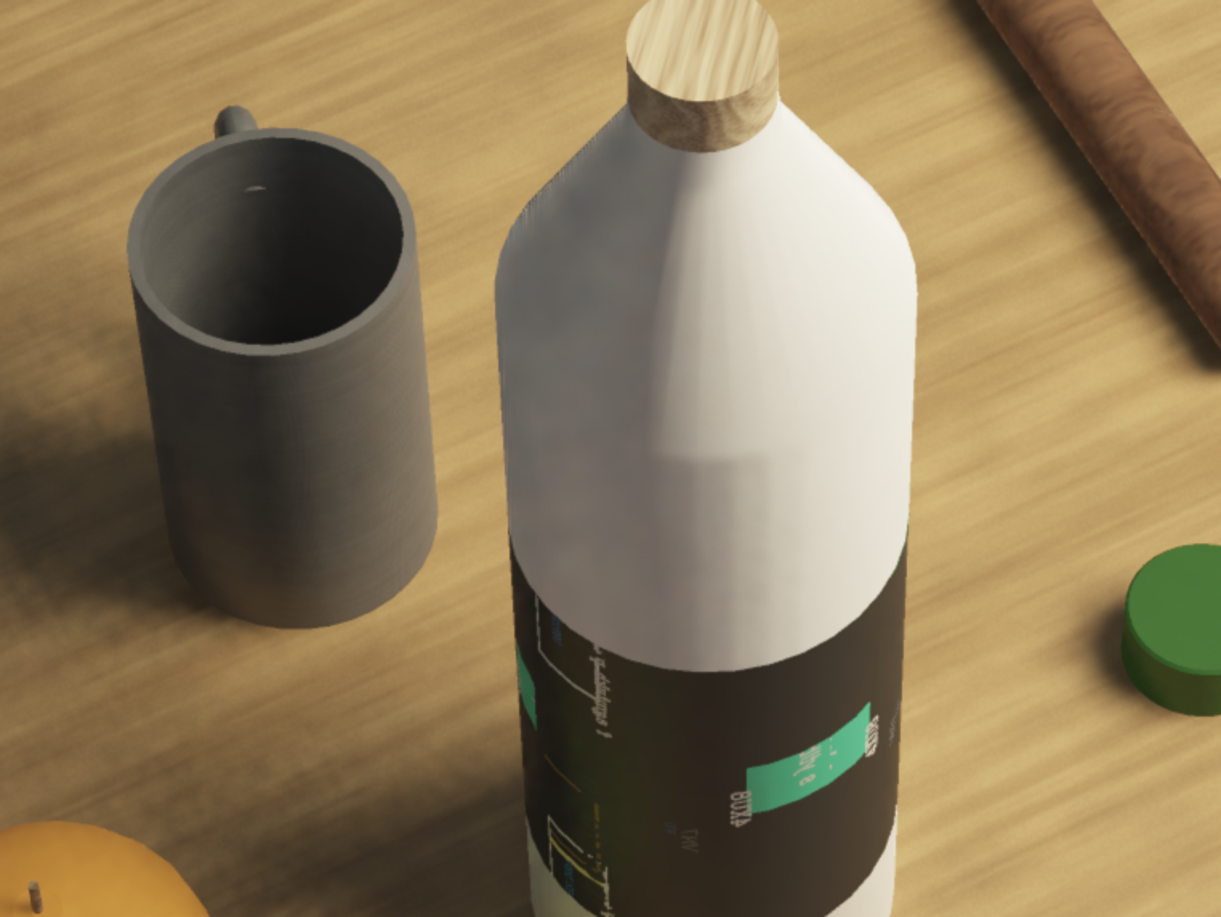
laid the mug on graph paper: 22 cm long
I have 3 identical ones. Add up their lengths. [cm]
66 centimetres
